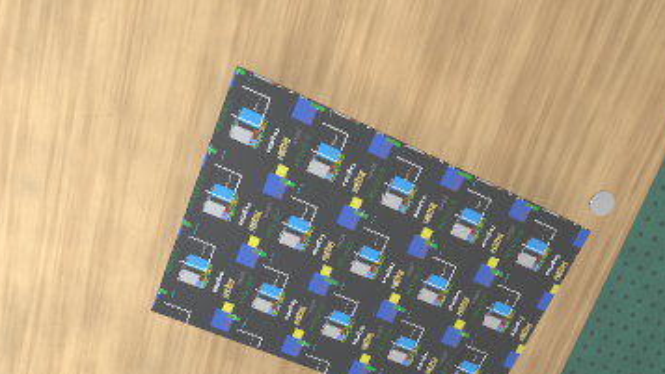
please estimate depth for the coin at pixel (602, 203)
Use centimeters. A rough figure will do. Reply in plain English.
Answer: Maybe 29 cm.
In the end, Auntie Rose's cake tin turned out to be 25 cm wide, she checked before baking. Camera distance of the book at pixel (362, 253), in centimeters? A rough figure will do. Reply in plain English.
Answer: That's 28 cm.
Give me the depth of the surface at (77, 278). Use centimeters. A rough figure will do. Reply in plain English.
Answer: I'd estimate 34 cm.
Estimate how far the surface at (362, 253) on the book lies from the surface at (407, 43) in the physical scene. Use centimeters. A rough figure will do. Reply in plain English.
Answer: Estimated: 14 cm.
